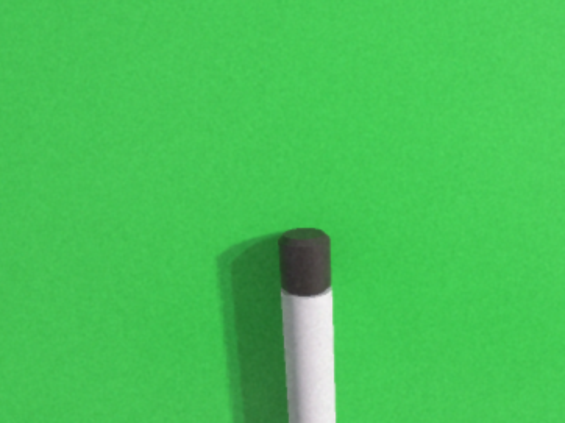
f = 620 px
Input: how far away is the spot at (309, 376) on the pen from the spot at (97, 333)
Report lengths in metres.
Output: 0.044 metres.
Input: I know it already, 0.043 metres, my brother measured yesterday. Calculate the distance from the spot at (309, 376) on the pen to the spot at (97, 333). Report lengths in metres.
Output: 0.043 metres.
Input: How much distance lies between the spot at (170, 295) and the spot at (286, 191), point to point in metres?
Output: 0.03 metres.
